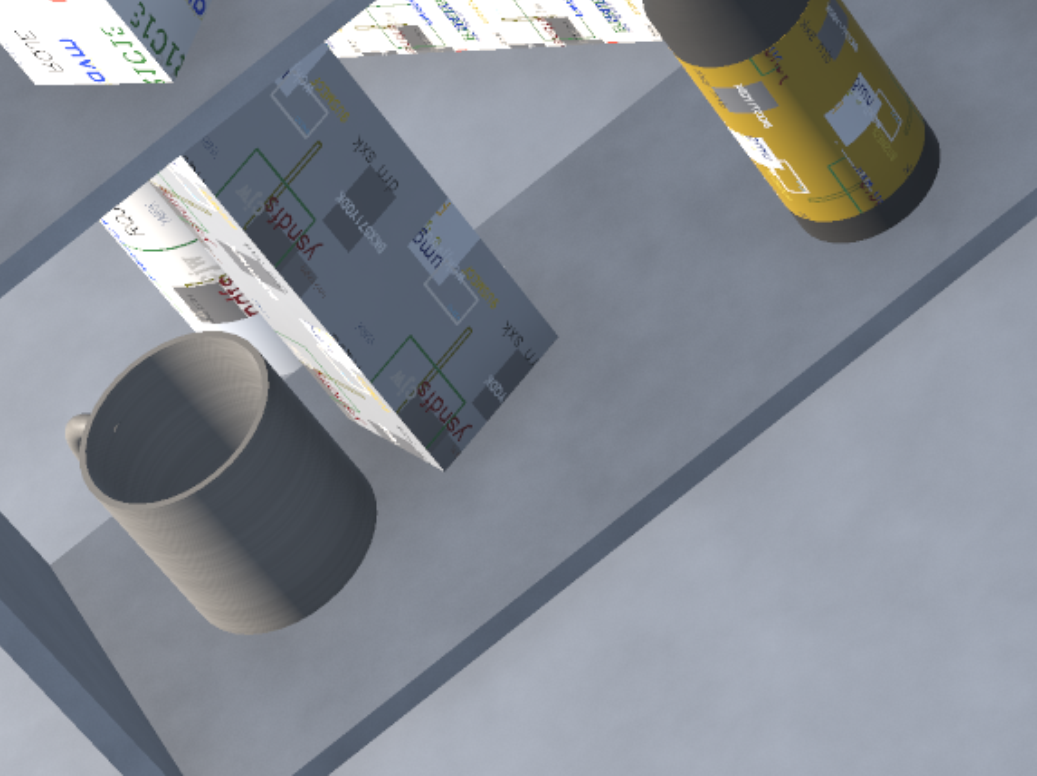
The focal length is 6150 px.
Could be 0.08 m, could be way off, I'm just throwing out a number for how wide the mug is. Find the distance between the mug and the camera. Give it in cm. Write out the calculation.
Actual span ≈ 8.7 cm
Edge pixels: (148, 555), (308, 411)
Apparent span = √((308 - 148)² + (555 - 411)²) = 215 px
Distance = focal length × actual span / apparent span = 6150 × 8.7 / 215 = 248.9 cm
